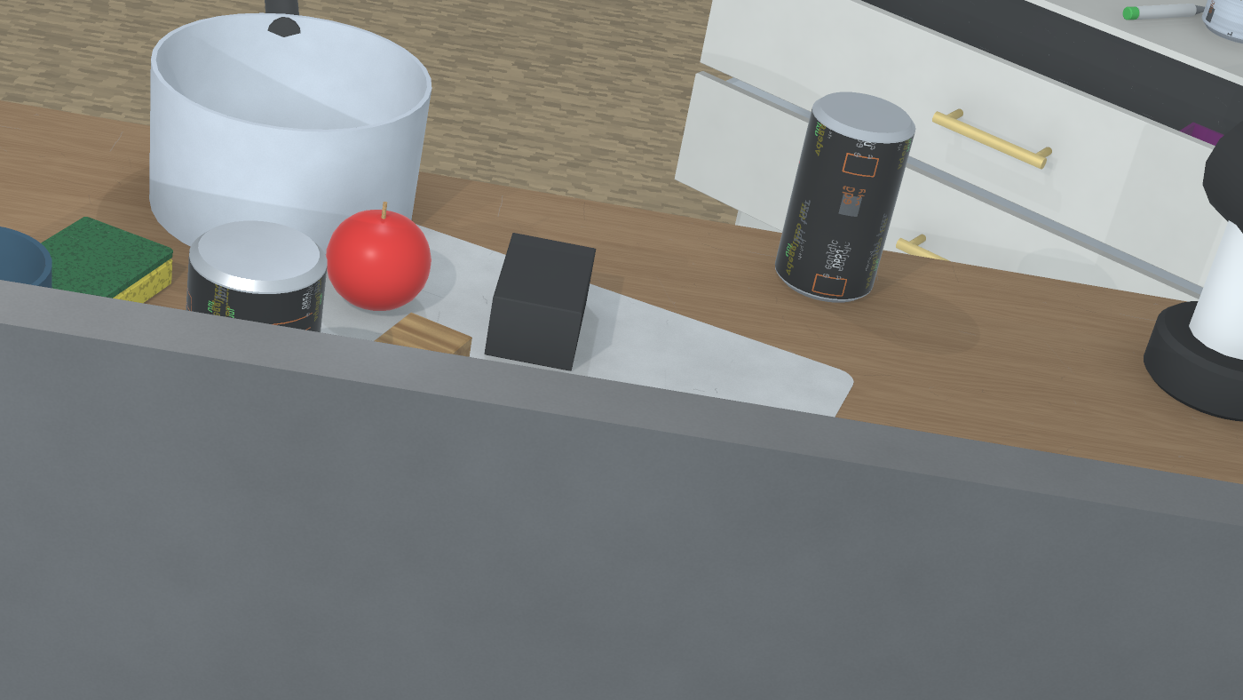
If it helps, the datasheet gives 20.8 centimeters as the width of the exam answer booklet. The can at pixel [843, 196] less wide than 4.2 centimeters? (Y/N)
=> N
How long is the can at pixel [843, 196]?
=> Roughly 13.4 centimeters at its longest.
